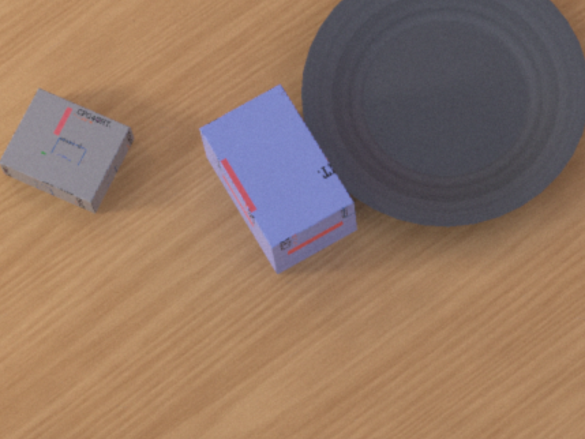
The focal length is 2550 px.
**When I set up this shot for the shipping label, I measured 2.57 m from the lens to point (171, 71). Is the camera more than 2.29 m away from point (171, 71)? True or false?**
true

